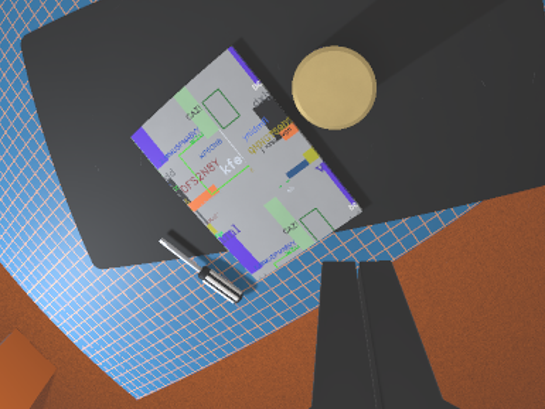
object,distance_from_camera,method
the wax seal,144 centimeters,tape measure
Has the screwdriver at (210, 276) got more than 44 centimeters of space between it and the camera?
Yes
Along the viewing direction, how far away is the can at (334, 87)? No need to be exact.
Around 33 centimeters
